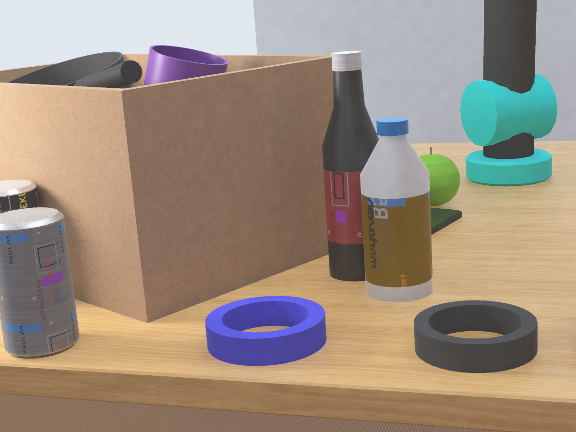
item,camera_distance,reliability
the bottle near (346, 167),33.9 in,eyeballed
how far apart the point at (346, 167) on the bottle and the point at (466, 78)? About 173.2 in.
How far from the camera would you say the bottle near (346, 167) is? About 36.4 in.
